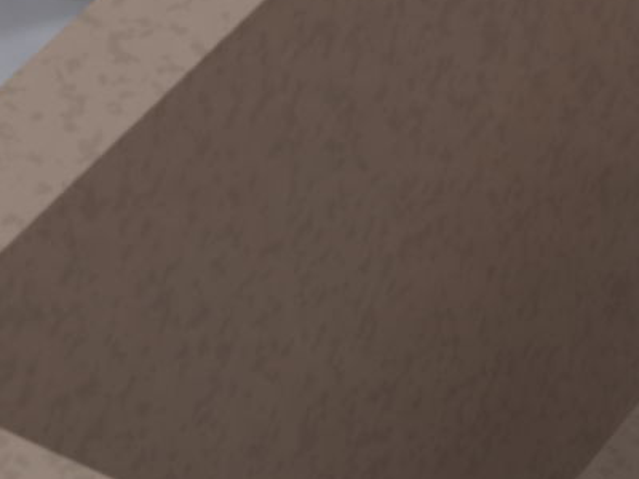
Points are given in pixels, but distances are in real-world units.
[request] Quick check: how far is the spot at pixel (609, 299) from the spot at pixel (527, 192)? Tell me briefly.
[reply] Just about 1.5 inches.
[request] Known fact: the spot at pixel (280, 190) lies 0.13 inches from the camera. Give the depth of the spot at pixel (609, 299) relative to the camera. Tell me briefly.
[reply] I'd estimate 18.2 inches.
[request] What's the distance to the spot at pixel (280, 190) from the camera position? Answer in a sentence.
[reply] It looks closer to 14.7 inches, so I'd double-check that 0.13 inches.
